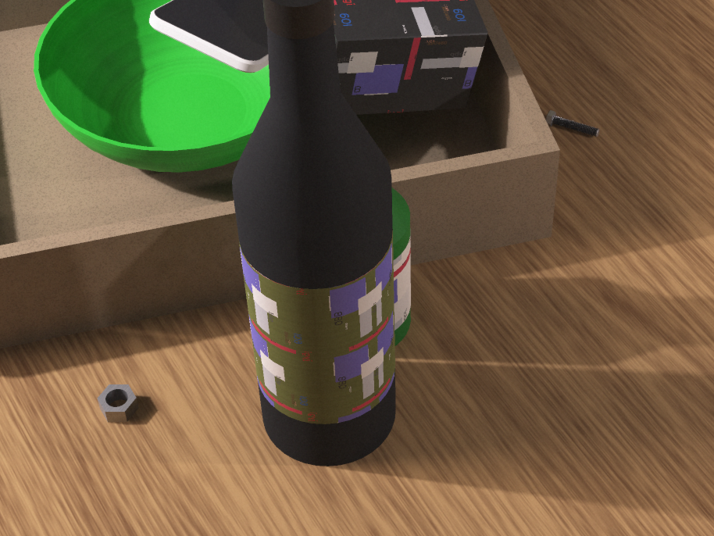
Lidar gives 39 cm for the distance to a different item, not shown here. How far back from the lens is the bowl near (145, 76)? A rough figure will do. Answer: 104 cm
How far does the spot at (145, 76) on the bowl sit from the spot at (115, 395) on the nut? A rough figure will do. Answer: 27 cm
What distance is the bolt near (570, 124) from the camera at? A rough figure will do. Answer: 100 cm
